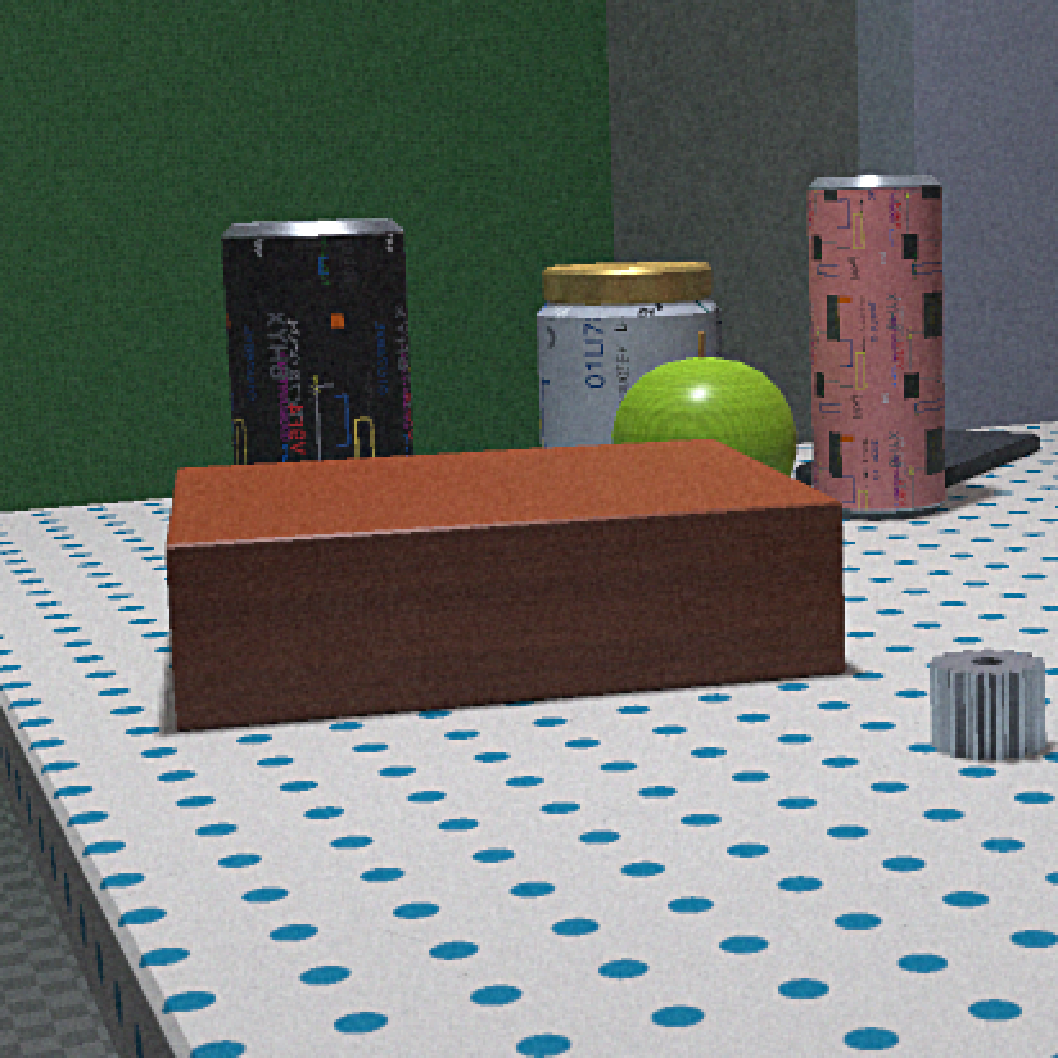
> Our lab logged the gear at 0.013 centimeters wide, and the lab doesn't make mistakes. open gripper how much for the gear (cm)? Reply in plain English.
About 2.6 centimeters, going by the photo. Is 0.013 centimeters a typo?
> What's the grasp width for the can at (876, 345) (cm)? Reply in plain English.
The can at (876, 345): about 5.1 centimeters.
